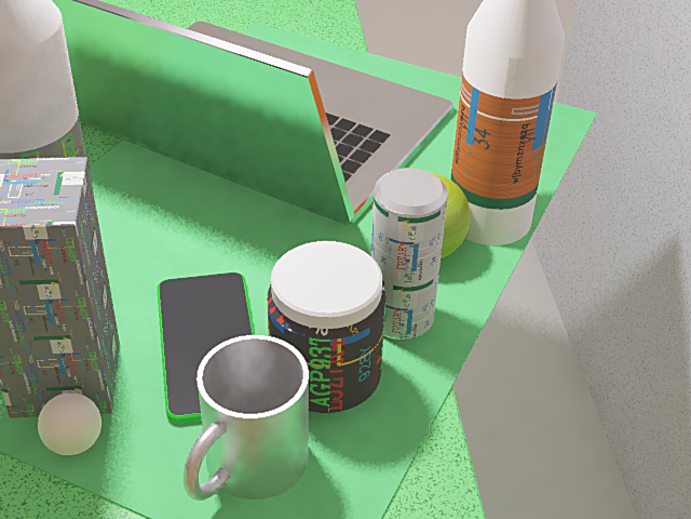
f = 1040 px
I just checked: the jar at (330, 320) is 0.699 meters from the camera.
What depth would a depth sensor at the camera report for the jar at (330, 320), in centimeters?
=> 69.9 centimeters.
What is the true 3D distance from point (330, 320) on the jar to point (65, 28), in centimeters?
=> Roughly 37 centimeters.
